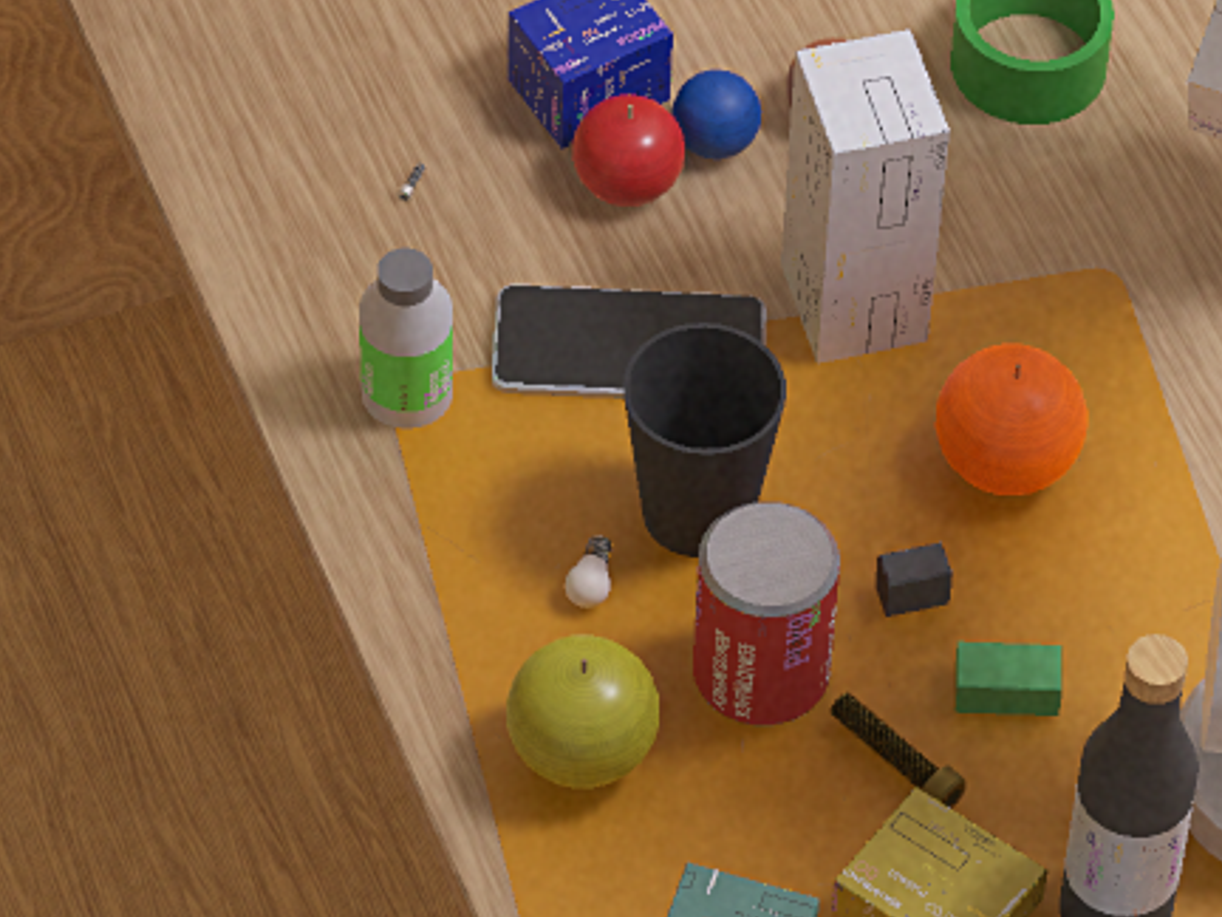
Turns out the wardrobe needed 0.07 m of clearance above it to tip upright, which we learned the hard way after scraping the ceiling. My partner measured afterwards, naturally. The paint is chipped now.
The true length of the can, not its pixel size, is 0.12 m.
